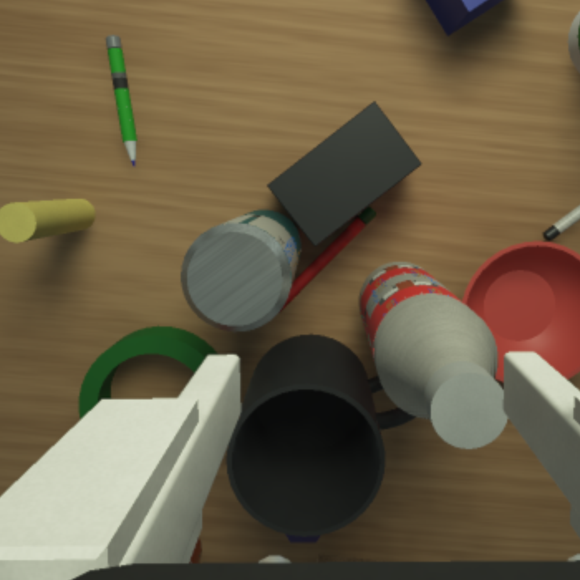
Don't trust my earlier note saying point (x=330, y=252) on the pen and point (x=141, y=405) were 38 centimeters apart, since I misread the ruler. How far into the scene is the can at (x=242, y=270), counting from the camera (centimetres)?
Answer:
25.7 centimeters or so.
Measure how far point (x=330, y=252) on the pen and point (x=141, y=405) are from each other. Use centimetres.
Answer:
Roughly 27.7 centimeters.
